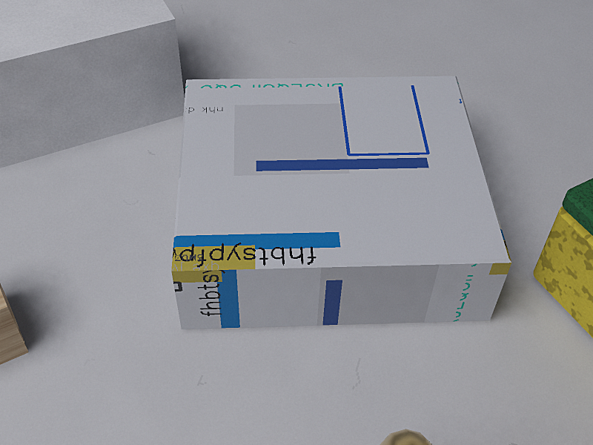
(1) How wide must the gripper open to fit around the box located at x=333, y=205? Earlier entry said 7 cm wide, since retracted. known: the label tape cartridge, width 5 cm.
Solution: My estimate is 9 cm.
